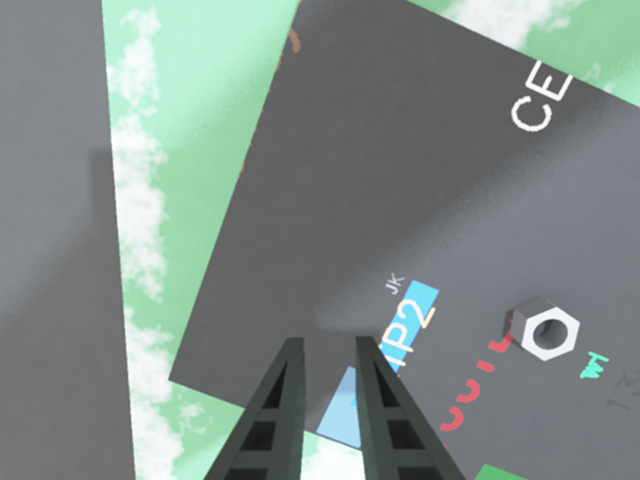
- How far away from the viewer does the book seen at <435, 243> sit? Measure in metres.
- 0.117 metres
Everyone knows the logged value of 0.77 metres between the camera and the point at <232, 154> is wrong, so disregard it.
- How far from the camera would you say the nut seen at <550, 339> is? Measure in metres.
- 0.119 metres
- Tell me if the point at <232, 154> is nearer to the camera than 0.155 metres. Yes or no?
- yes
